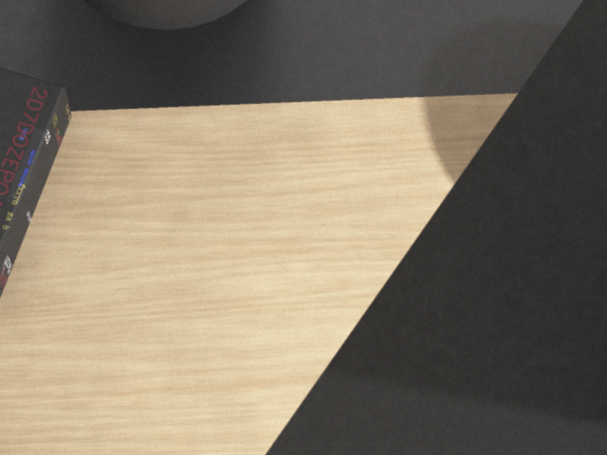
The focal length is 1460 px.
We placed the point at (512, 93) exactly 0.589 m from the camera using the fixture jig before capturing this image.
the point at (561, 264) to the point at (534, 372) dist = 0.022 m
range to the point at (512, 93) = 0.589 m
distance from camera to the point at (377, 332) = 0.27 m
